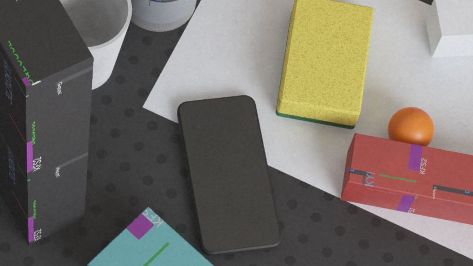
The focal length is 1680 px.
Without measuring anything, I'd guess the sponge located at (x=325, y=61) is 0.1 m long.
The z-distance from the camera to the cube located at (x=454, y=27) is 1.47 m.
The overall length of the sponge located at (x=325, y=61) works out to 0.11 m.
